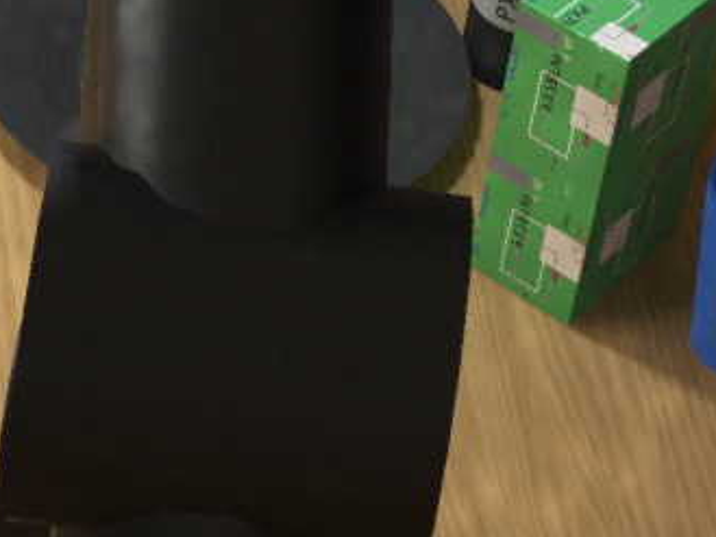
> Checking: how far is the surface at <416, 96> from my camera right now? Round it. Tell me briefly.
About 67 inches from the camera.
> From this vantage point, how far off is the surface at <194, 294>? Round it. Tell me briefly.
36 inches or so.
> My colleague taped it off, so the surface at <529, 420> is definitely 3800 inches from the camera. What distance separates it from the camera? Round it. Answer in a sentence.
I think there's been a mix-up: it looks like 61 inches, not 3800 inches.
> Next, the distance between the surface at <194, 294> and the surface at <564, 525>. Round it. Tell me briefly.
About 25 inches.
